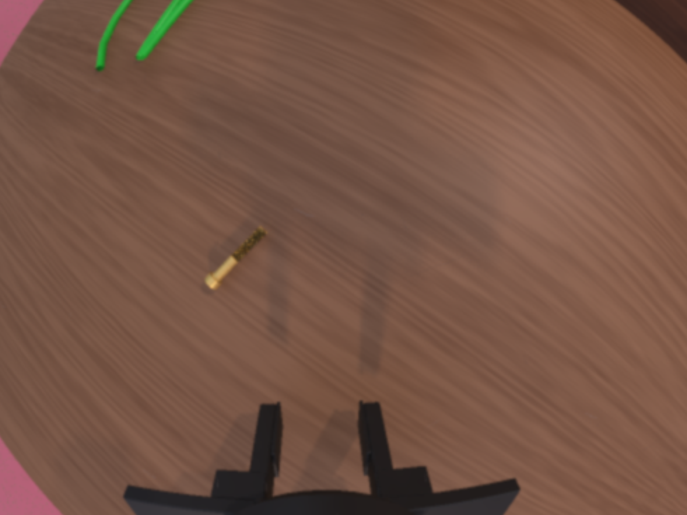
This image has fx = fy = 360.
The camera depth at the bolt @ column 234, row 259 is 6.1 in.
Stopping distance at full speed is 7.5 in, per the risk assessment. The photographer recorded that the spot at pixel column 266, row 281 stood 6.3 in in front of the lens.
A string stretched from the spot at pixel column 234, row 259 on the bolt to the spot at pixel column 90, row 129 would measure 5.6 in.
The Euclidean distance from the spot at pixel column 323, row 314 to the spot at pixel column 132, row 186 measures 5 in.
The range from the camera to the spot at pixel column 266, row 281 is 6.3 in.
